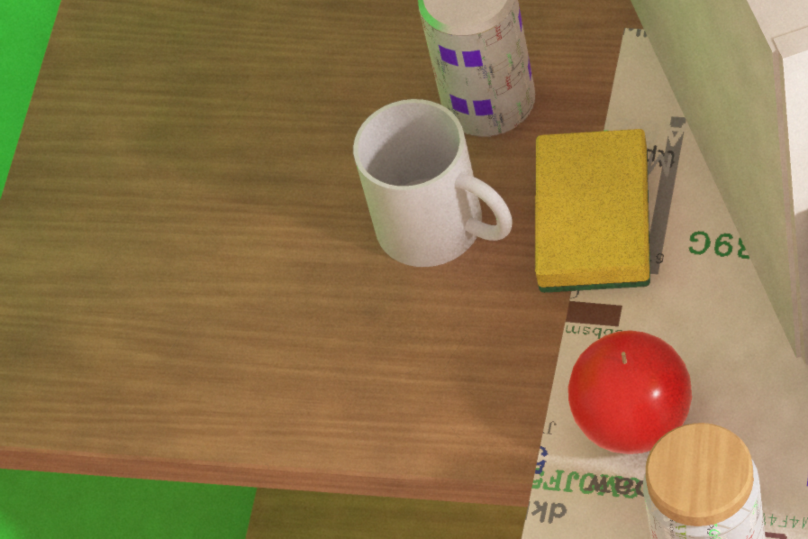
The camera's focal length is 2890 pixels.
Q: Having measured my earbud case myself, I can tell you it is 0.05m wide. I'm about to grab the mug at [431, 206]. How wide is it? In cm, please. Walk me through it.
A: Distance ≈ 190.2 cm
Edges: (367, 205), (469, 161)
Size in the image = √((469 - 367)² + (205 - 161)²) = 111 px
Real size = distance · size in the image / focal length = 190.2 · 111 / 2890 = 7.3 cm
